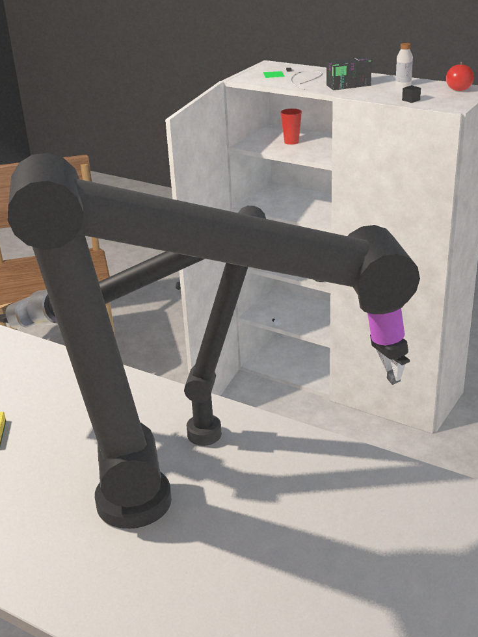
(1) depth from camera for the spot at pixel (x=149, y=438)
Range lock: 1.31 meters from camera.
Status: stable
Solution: 1.31 meters.
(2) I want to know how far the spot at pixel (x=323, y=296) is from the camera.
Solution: ~2.83 meters.
